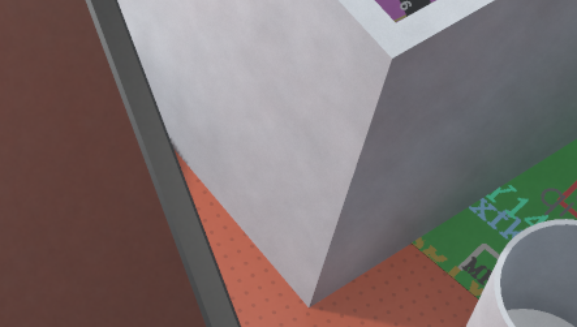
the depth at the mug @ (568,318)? It's 40.7 inches away.
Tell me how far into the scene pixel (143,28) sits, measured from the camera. Its depth is about 40.3 inches.
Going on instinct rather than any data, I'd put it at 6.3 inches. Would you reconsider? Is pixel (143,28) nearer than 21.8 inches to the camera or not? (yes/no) no
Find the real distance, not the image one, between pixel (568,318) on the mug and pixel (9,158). About 18.1 inches apart.
